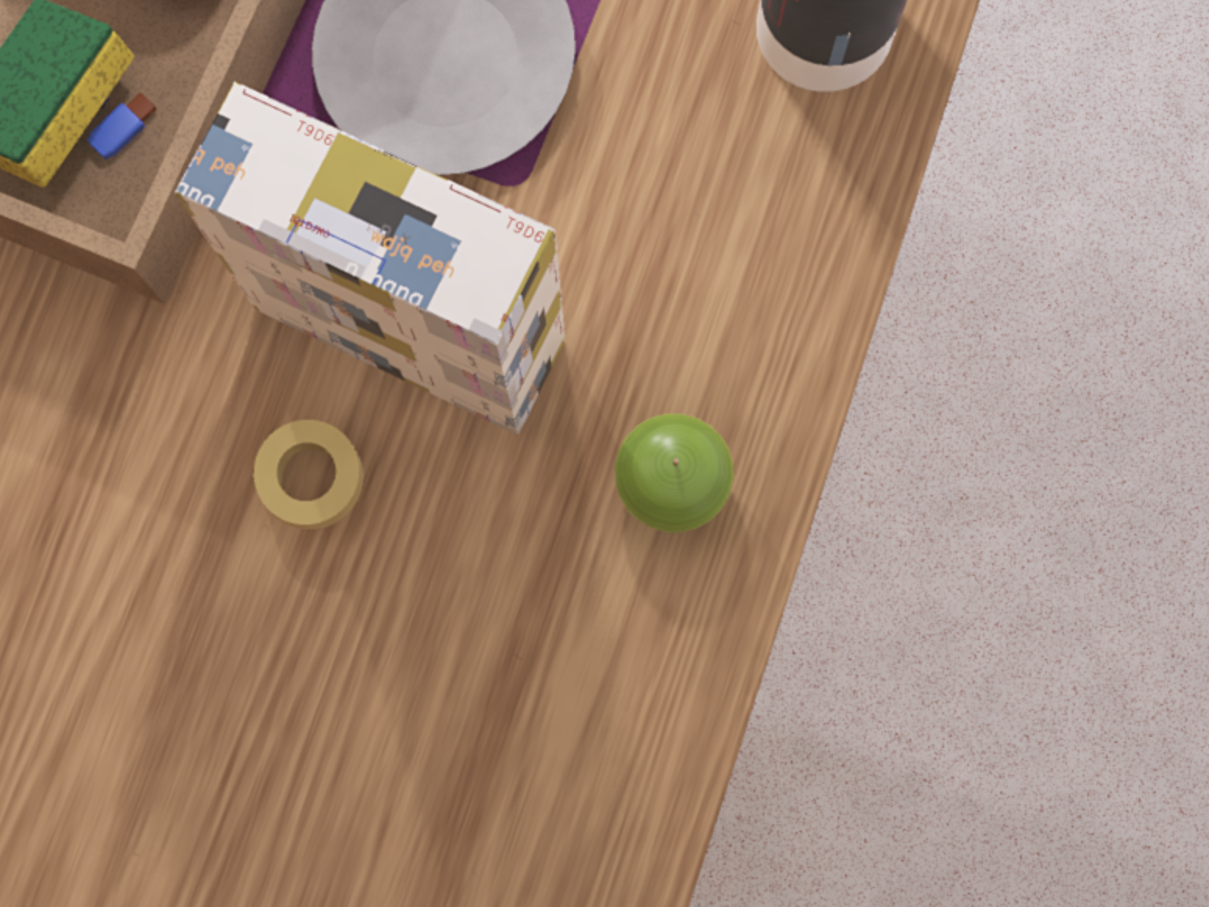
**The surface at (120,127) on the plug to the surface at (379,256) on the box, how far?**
299 mm

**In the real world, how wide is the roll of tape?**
58 mm

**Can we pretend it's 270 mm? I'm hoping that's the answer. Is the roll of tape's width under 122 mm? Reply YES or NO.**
YES

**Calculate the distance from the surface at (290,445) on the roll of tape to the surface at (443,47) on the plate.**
243 mm

